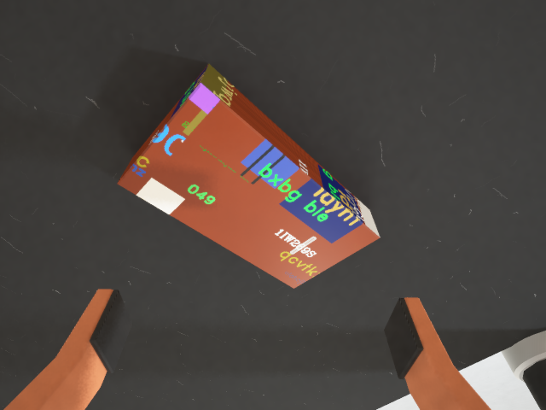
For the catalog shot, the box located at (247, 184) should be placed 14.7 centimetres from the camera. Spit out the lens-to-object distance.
15.4 centimetres
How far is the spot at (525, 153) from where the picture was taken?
17.5 centimetres
